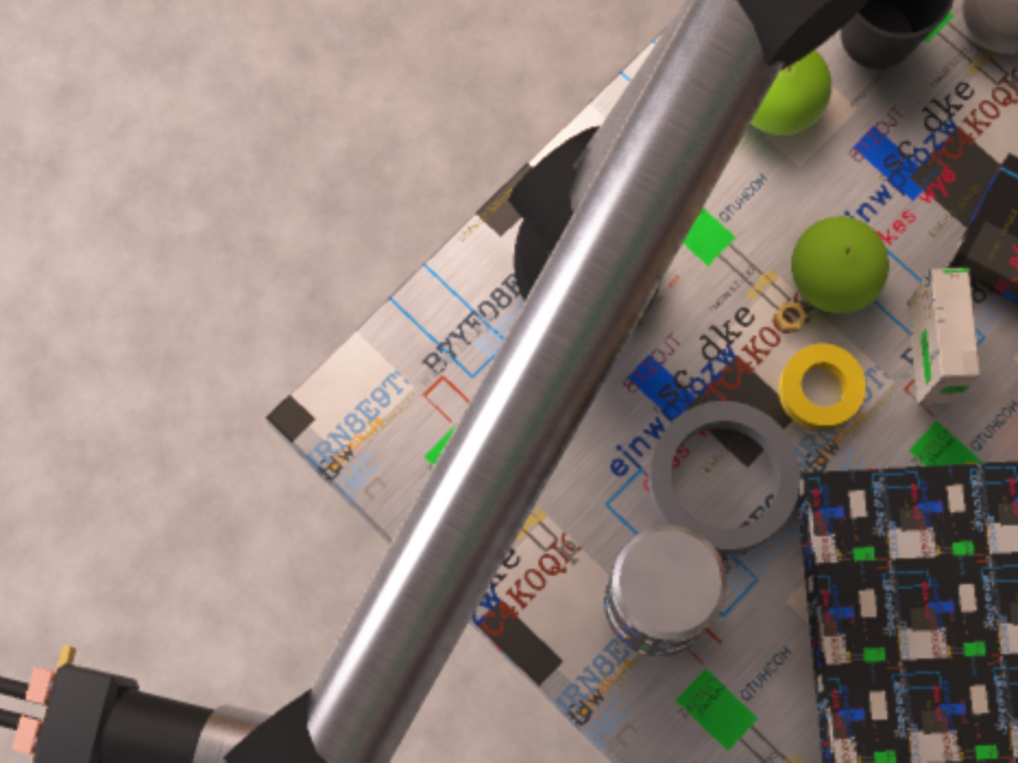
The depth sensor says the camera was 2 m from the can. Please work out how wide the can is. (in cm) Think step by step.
Depth ≈ 200.0 cm (your figure)
Opposite edges: (616, 567), (715, 616)
Size in the image = √((715 − 616)² + (616 − 567)²) = 110 px
Focal length ≈ 2230 px
Physical size = depth × size in the image / focal length = 200.0 × 110 / 2230 = 9.9 cm
